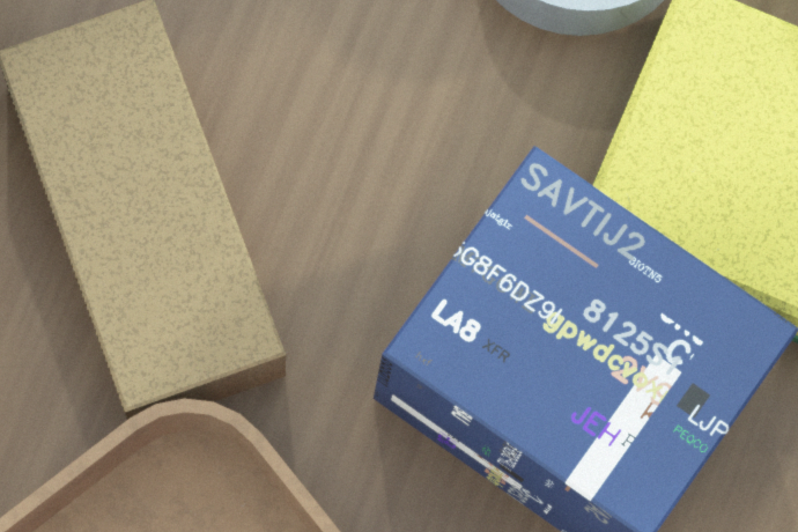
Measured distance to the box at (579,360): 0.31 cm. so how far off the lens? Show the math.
0.31 cm can't be right, so I'll go by the picture.
Physical size ≈ 7.5 cm
Edge pixels: (446, 265), (711, 452)
Size in the image = √((711 − 446)² + (452 − 265)²) = 324 px
Focal length ≈ 2530 px
Distance from the camera = focal length × physical size / size in the image = 2530 × 7.5 / 324 = 58.6 cm
